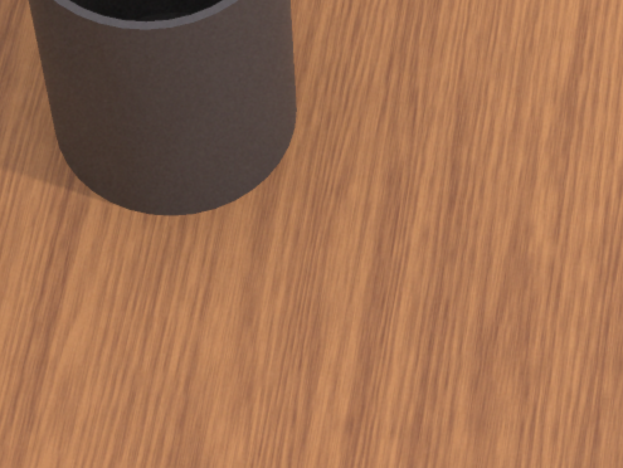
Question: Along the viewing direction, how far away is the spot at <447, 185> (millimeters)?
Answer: 968 mm

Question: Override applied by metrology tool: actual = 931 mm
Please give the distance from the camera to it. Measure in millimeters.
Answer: 931 mm

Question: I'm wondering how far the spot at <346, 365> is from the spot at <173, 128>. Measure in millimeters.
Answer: 96 mm

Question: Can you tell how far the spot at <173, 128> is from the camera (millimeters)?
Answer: 882 mm

